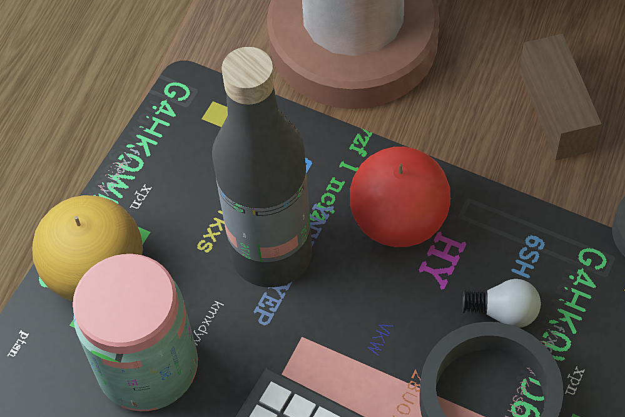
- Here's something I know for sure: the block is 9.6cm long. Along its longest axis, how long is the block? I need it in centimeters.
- 9.6cm.
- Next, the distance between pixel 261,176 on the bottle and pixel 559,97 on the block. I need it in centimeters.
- Around 27.6cm.
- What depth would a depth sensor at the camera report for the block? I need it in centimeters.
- Around 104cm.
